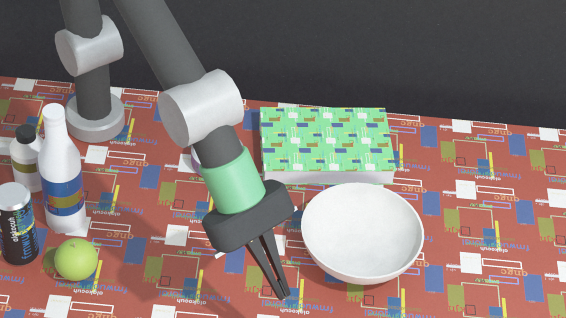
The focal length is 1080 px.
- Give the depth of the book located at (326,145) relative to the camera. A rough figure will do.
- 1.8m
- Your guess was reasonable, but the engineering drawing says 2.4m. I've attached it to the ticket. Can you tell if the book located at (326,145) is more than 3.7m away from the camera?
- no
